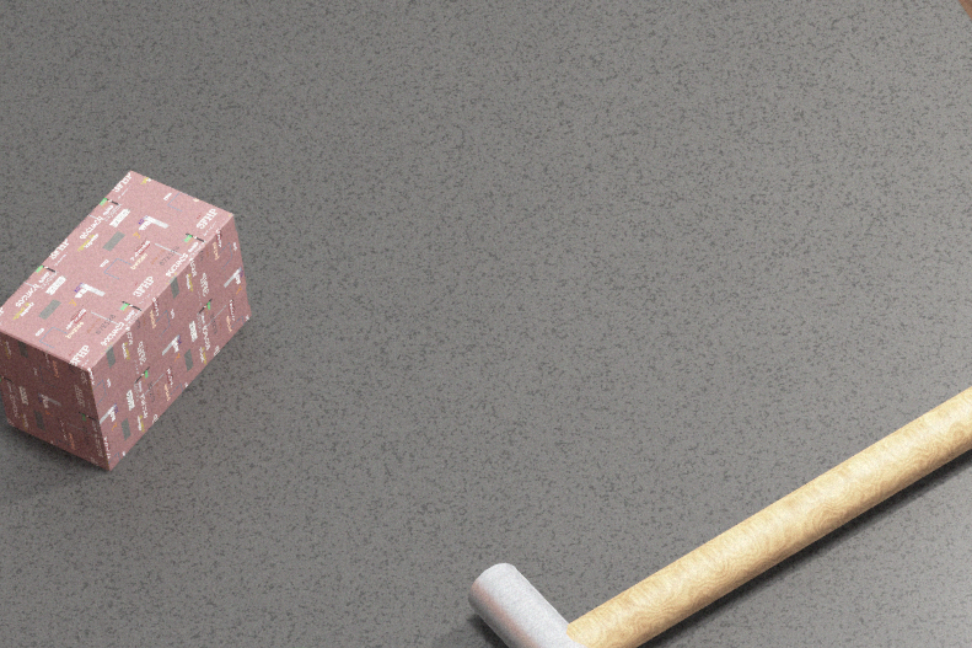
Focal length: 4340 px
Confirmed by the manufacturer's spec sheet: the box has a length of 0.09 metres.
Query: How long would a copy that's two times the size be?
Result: 0.18 metres
